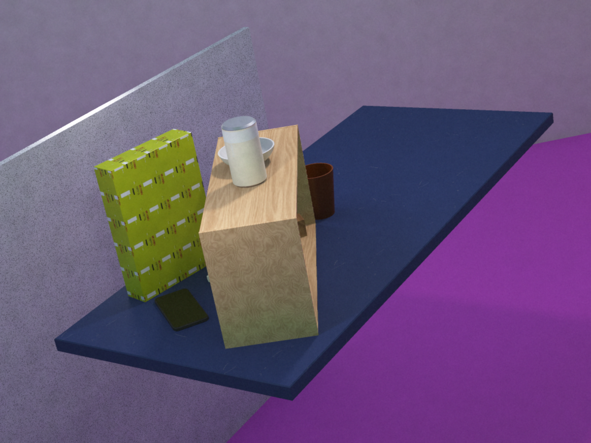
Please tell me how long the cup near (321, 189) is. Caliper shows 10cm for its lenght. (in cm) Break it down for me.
Physical span ≈ 10.0 cm (as stated)
Answer: 10.0 cm
